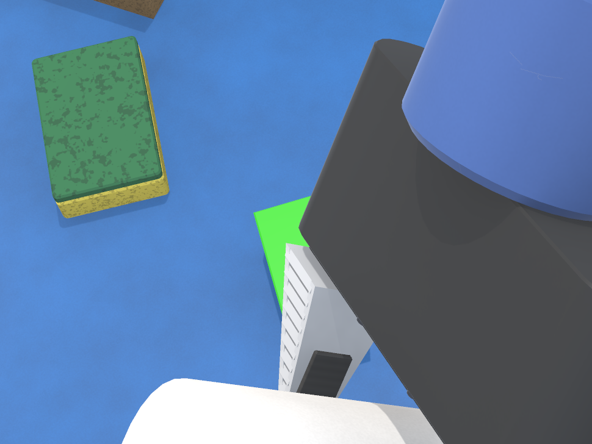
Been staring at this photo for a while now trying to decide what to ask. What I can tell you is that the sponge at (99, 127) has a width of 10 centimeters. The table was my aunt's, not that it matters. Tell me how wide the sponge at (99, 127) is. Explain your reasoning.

Real size ≈ 10.0 cm, as given
No estimate is needed, so the answer is 10.0 cm.
